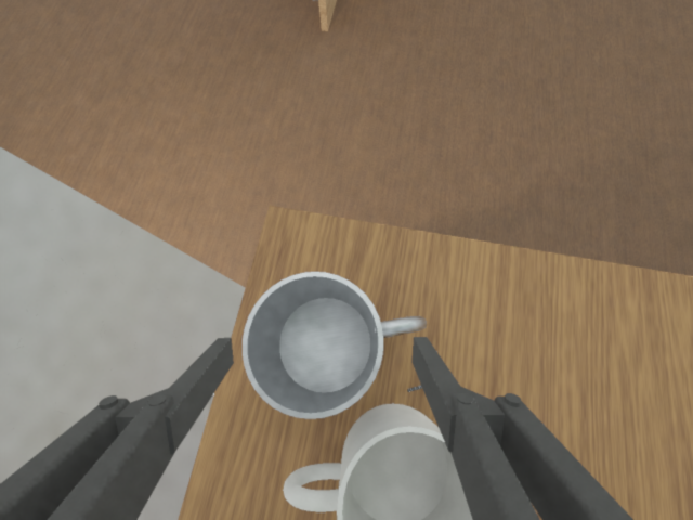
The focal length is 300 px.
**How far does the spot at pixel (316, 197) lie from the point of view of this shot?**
That's 127 cm.

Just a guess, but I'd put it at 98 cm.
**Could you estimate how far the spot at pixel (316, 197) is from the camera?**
It's 127 cm away.

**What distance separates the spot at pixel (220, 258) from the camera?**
It's 120 cm away.

